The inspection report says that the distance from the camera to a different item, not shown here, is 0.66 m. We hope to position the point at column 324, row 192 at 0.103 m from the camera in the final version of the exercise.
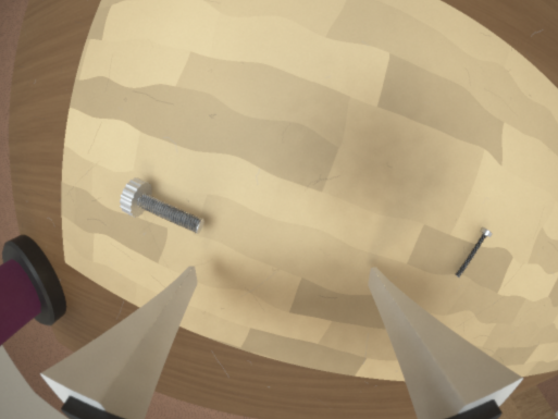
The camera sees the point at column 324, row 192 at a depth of 0.117 m.
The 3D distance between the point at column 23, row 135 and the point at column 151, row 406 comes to 2.154 m.
